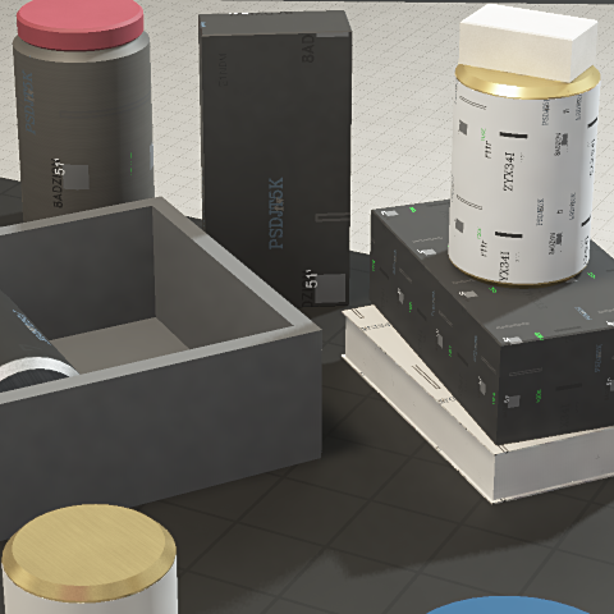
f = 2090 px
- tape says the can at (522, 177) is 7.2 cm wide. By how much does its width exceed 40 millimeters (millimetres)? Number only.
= 32
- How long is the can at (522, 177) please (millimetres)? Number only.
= 112
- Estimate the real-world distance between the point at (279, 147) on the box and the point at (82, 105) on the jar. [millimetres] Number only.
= 149
